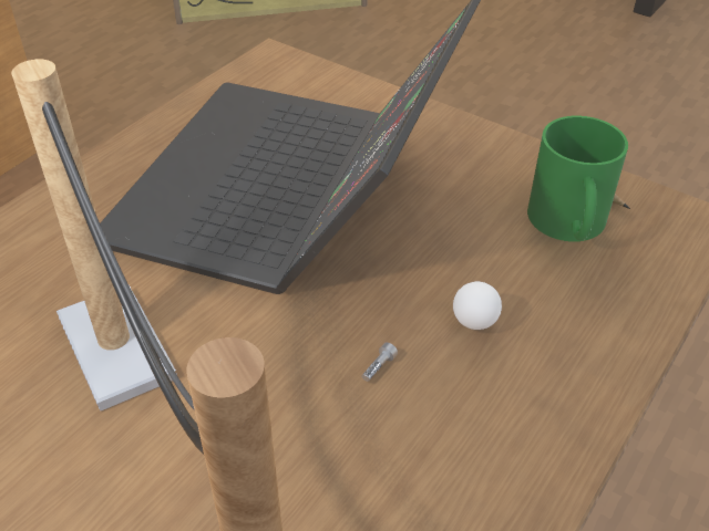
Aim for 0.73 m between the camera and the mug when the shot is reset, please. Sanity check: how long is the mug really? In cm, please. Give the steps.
Depth ≈ 82.3 cm
Edge pixels: (565, 240), (590, 117)
Span in pixels = √((590 - 565)² + (240 - 117)²) = 126 px
Focal length ≈ 830 px
Actual span = depth · span in pixels / focal length = 82.3 · 126 / 830 = 12.5 cm
